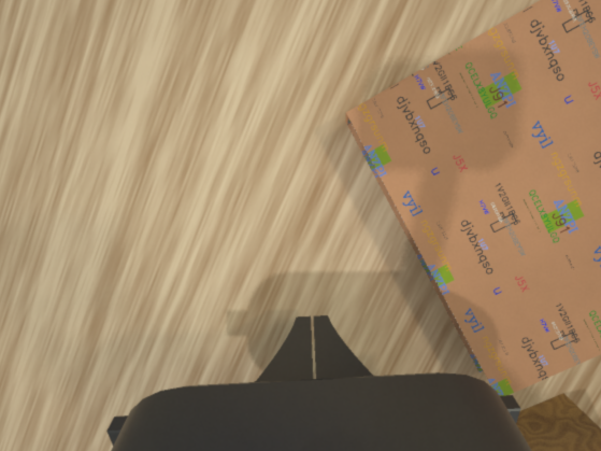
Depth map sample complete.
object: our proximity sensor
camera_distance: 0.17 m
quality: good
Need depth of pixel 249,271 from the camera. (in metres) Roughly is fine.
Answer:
about 0.19 m
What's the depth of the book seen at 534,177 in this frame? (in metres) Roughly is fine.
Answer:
about 0.15 m
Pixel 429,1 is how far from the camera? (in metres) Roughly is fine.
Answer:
about 0.16 m
